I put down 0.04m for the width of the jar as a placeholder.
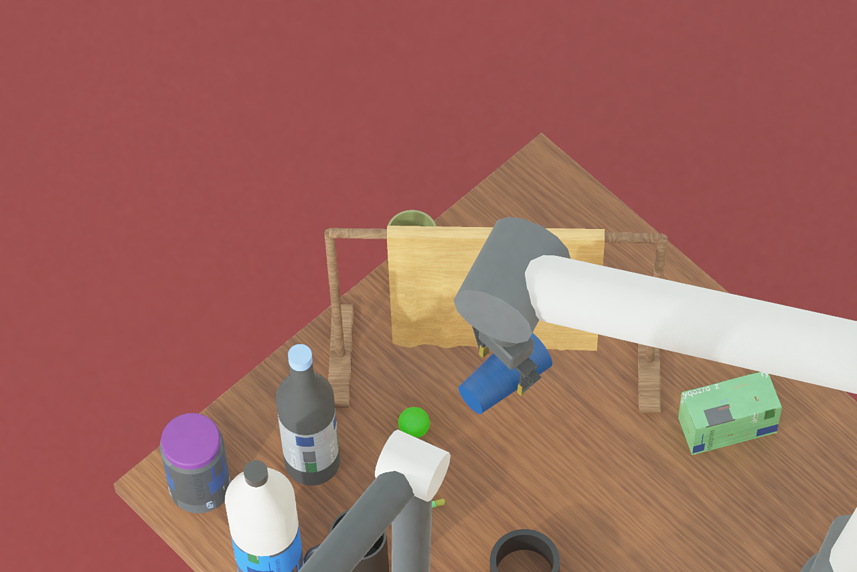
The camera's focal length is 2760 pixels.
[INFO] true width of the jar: 0.08m
